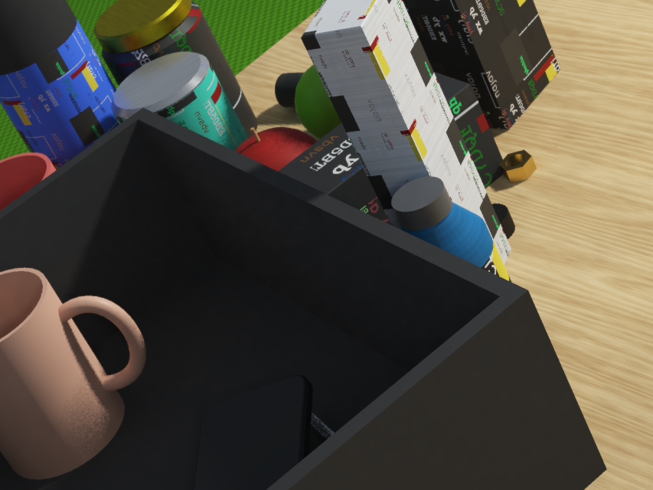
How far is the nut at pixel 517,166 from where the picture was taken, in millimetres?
approx. 1087mm
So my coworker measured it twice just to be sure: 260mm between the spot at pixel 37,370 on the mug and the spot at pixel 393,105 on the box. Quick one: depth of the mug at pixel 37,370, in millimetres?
approx. 985mm
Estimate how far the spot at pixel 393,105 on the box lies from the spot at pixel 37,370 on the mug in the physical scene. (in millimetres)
260mm
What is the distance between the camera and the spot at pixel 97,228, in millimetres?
approx. 1093mm
